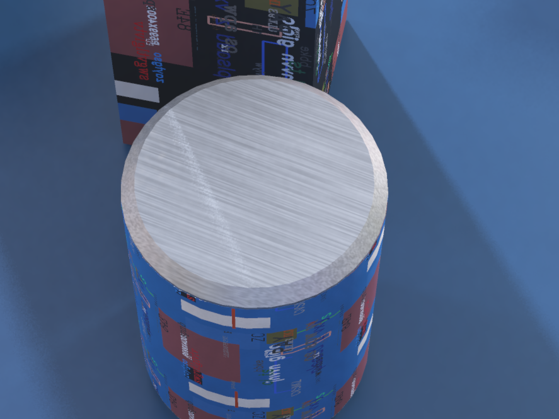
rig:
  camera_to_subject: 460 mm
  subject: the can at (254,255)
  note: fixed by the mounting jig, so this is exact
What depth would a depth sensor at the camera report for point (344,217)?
Seen from the camera, point (344,217) lies at a depth of 466 mm.

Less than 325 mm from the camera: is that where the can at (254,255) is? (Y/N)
N

